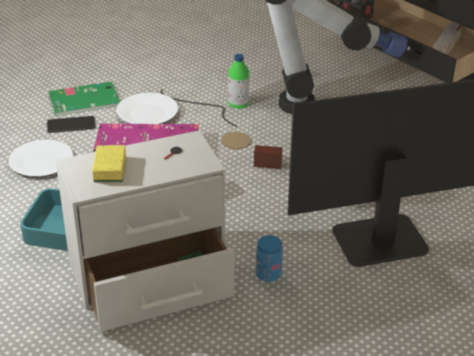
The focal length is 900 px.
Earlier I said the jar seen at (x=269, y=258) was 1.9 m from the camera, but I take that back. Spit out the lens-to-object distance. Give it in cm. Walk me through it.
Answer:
Real span: about 6.1 cm
Opposite edges: (256, 258), (281, 258)
Span in pixels = 281 - 256 = 25 px
Depth = focal length * real span / span in pixels = 900 * 6.1 / 25 = 219.6 cm
